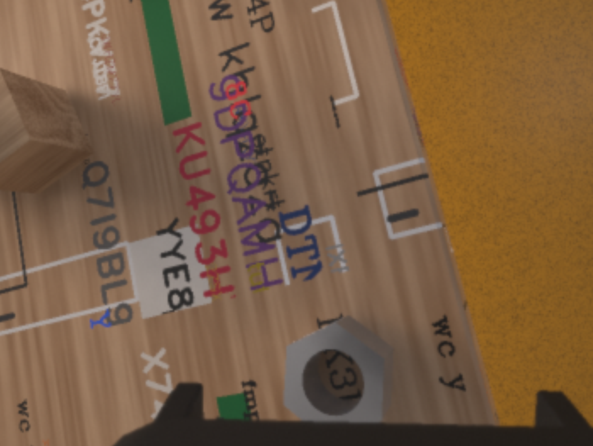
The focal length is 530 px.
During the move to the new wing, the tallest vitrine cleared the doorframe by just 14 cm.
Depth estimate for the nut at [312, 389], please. 21.4 cm
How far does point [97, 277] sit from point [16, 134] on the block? 7.6 cm
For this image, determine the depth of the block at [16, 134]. 23.5 cm
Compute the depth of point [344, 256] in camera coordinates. 22.3 cm
